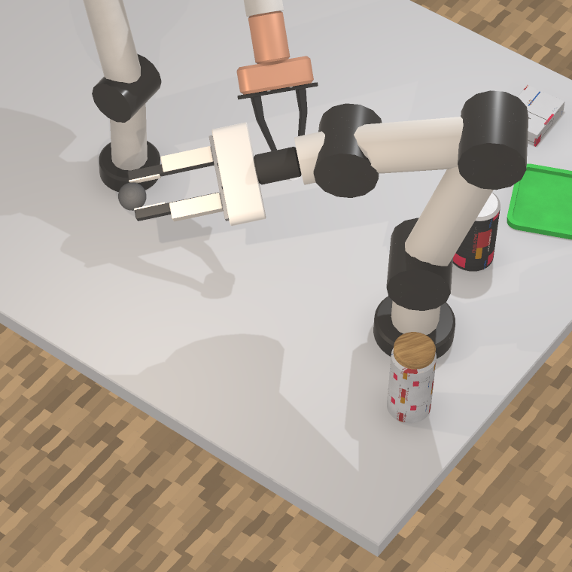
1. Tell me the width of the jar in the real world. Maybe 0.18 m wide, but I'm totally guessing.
Around 0.06 m, I'd say.
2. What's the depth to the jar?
Close to 3.24 m.
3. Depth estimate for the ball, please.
Somewhere near 3.28 m.
